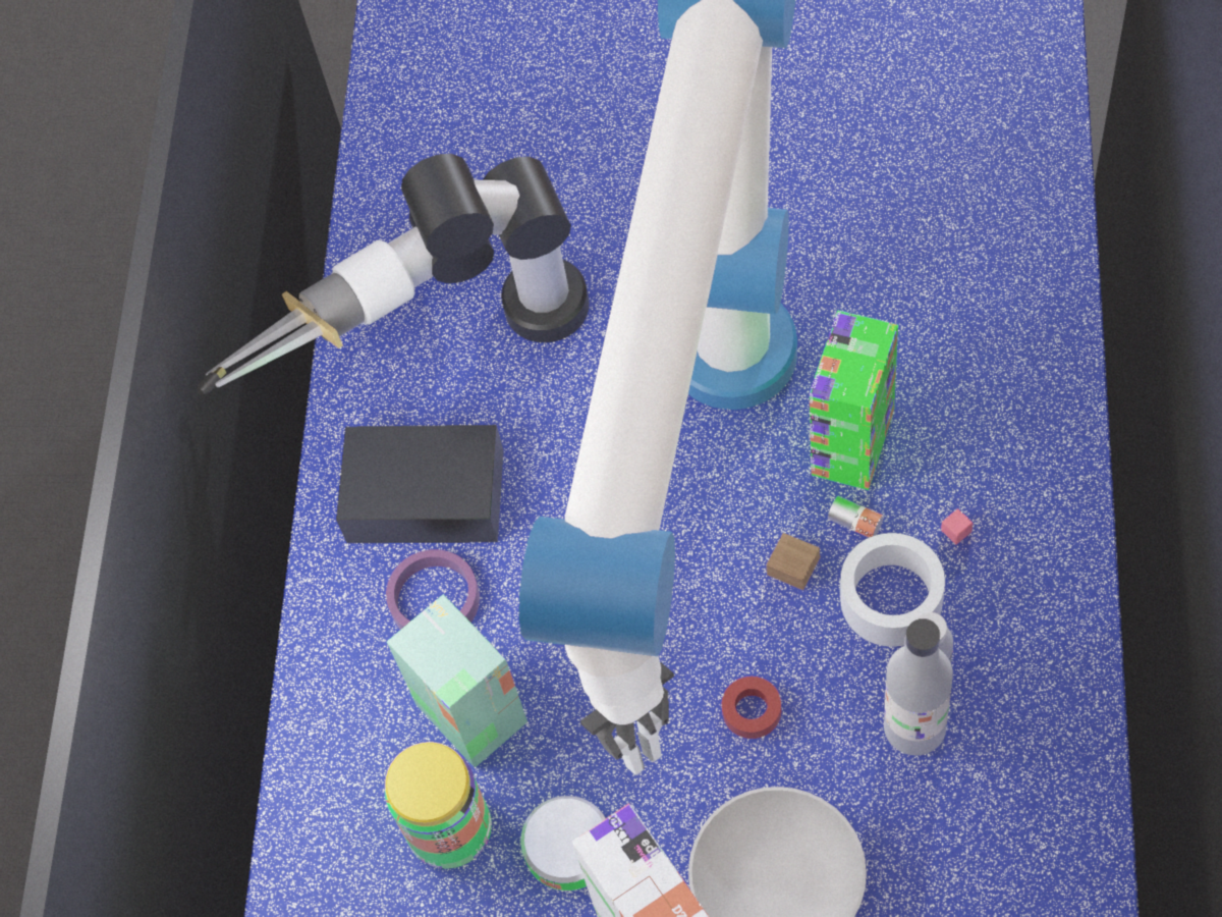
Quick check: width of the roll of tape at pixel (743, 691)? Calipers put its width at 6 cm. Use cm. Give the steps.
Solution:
True span ≈ 6.0 cm (from the question)
No estimate is needed, so the answer is 6.0 cm.
